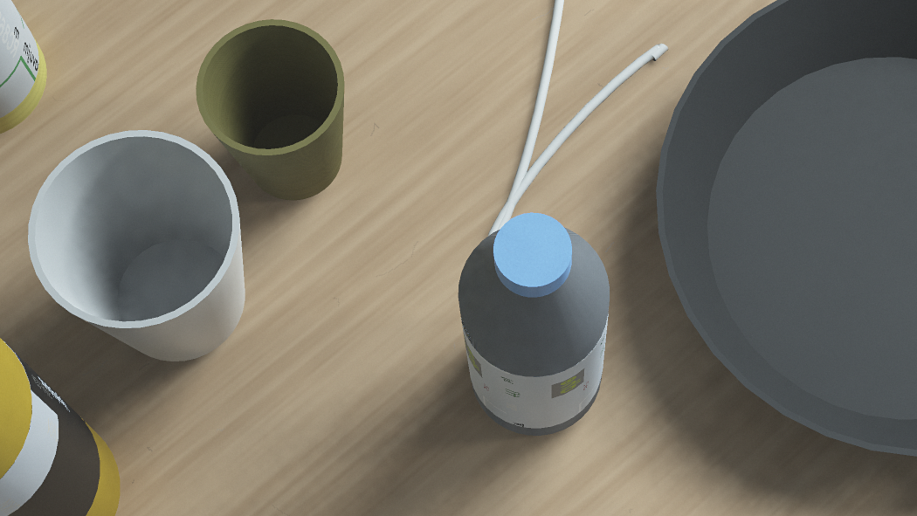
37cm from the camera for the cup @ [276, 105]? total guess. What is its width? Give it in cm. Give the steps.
Distance ≈ 84.5 cm
Edges: (225, 35), (339, 168)
Size in pixels = sqrt((339 - 225)^2 + (168 - 35)^2) = 175 px
Focal length ≈ 1820 px
True size = distance * size in pixels / focal length = 84.5 * 175 / 1820 = 8.1 cm
